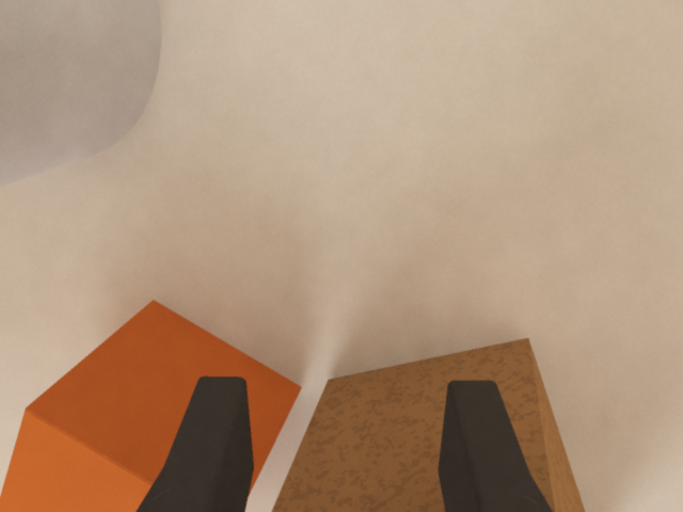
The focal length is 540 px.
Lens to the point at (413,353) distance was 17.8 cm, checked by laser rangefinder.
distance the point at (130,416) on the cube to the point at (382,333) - 8 cm
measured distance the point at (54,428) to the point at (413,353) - 10.6 cm
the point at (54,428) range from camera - 13.9 cm
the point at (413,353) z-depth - 17.8 cm
